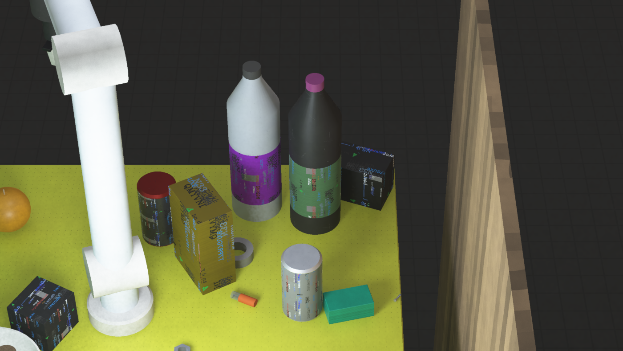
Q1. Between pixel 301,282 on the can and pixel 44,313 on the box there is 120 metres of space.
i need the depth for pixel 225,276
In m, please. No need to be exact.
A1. 2.5 metres

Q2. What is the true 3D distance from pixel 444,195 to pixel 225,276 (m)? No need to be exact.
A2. 1.4 metres

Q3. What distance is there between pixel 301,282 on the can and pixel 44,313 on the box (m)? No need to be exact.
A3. About 0.4 metres, going by the photo. Is 120 metres a typo?

